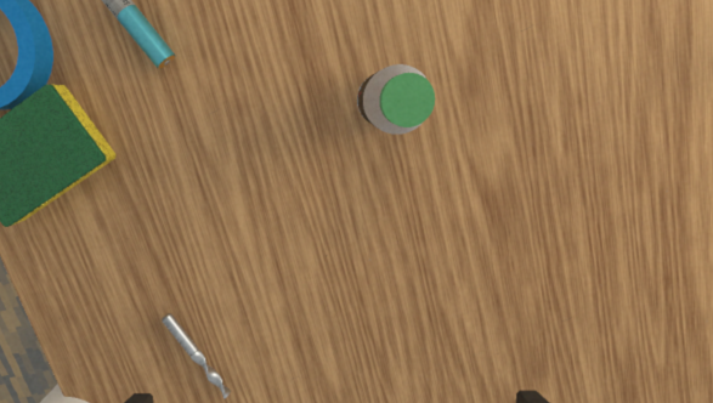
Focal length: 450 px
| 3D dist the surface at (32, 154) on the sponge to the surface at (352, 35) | 11 inches |
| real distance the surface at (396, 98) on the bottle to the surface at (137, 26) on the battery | 8.8 inches |
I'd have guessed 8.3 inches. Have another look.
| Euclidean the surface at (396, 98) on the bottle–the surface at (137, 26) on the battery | 8.8 inches |
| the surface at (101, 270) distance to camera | 16 inches |
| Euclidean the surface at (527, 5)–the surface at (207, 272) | 13.9 inches |
